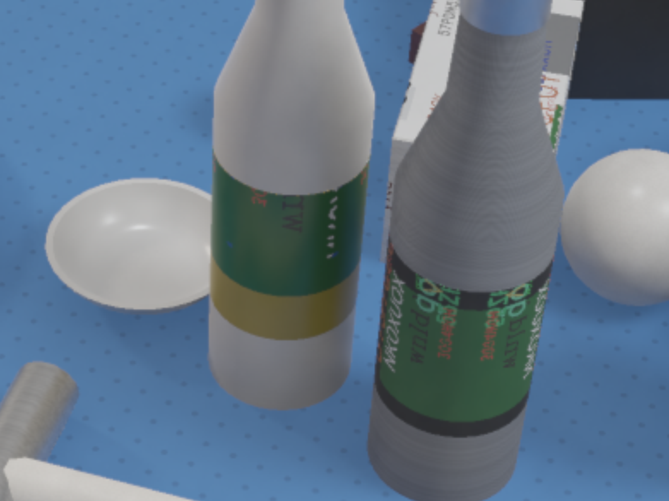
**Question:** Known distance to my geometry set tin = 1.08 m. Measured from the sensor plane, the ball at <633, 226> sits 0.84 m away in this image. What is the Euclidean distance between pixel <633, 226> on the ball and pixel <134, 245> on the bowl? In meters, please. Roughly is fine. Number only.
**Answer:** 0.22

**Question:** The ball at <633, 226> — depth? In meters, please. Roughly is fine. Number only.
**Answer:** 0.84

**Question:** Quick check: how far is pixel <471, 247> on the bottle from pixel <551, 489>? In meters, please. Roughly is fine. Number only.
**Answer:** 0.15

